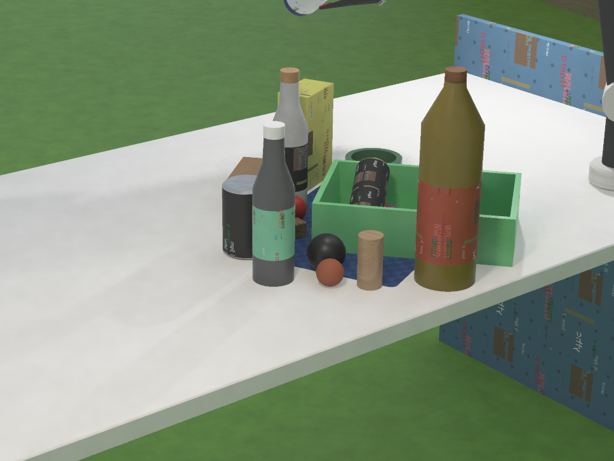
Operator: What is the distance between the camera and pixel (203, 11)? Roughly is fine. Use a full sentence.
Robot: Pixel (203, 11) has a depth from the camera of 621cm.
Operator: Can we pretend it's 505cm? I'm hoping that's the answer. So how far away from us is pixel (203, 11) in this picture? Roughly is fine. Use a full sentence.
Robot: Along the camera's viewing axis, pixel (203, 11) is 621cm out.
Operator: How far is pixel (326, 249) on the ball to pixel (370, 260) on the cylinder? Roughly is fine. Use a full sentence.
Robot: In the real scene, pixel (326, 249) on the ball and pixel (370, 260) on the cylinder are separated by 7cm, point to point.
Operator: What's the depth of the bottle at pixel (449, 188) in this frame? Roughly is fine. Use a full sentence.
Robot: Seen from the camera, the bottle at pixel (449, 188) lies at a depth of 191cm.
